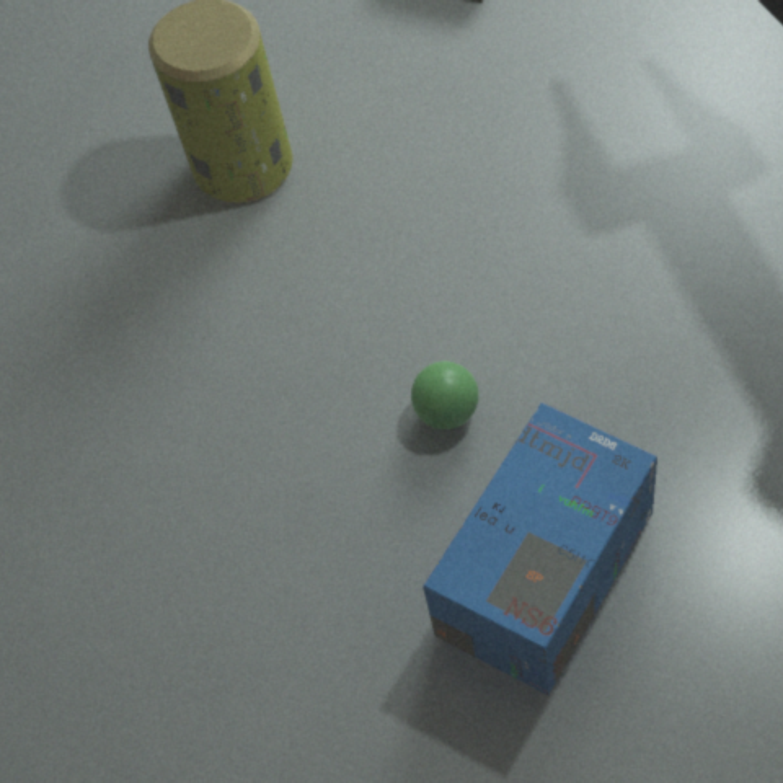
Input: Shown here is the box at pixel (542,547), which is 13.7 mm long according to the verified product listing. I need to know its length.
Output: 13.7 mm can't be right. It looks like about 13.7 centimetres.
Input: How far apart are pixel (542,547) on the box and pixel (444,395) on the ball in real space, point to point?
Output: My estimate is 12.8 centimetres.
